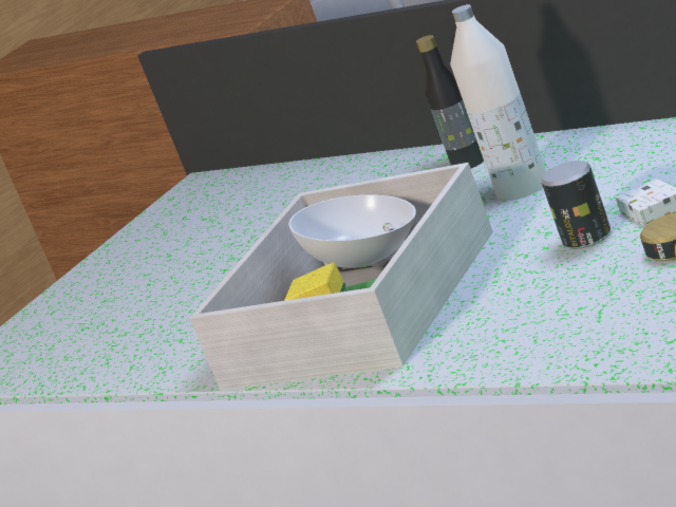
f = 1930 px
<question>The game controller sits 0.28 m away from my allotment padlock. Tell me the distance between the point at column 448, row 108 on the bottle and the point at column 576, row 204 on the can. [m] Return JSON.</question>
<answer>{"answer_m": 0.51}</answer>
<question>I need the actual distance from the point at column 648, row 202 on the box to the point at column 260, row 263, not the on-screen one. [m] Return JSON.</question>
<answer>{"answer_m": 0.58}</answer>
